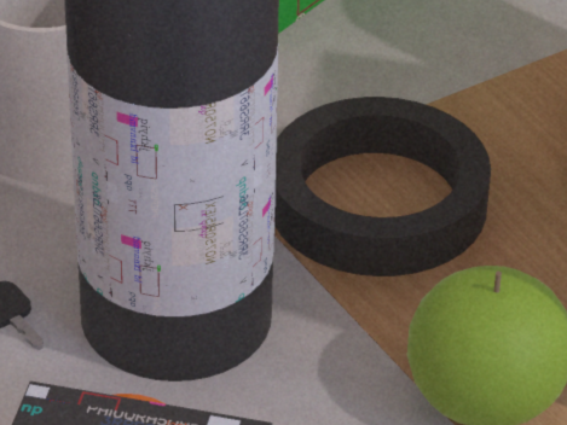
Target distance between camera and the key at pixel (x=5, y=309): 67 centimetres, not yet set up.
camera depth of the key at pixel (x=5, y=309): 110 centimetres
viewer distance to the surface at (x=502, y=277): 103 centimetres
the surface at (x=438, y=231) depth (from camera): 112 centimetres
